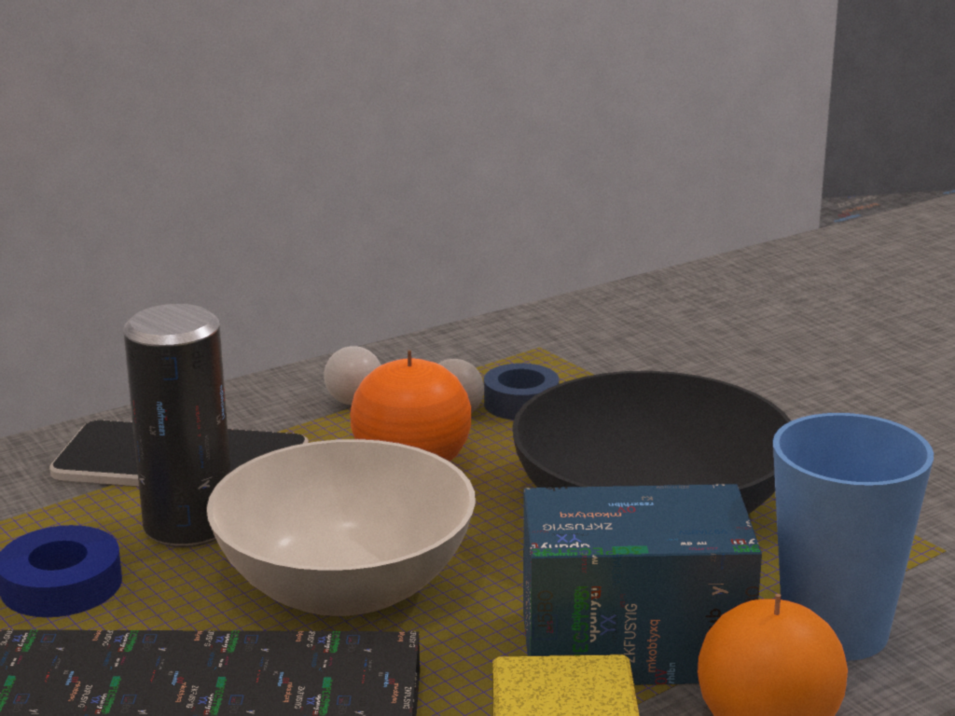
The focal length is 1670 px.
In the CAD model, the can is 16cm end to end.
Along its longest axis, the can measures 16cm.
